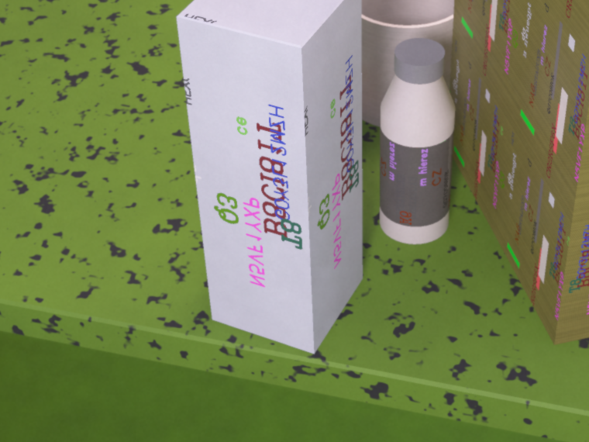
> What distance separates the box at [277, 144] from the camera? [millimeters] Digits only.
628
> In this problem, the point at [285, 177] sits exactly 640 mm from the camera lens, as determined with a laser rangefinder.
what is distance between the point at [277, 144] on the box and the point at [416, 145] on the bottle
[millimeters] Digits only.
137
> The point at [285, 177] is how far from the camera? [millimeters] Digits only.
640
